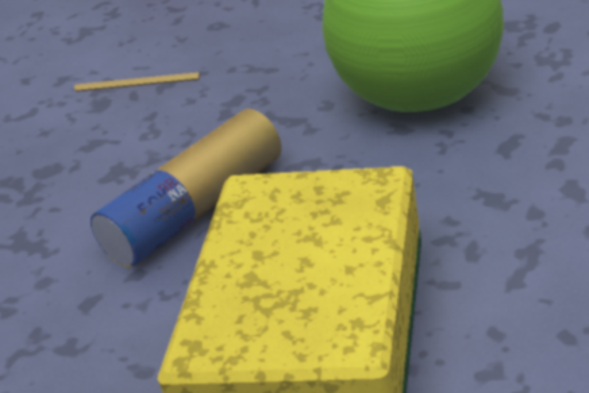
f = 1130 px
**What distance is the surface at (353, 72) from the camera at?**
Roughly 15.7 inches.

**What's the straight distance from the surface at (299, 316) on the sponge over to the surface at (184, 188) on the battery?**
Estimated: 3.8 inches.

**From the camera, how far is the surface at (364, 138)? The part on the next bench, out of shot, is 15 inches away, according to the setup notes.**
Maybe 16.2 inches.

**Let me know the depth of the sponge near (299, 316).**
It's about 11.5 inches away.

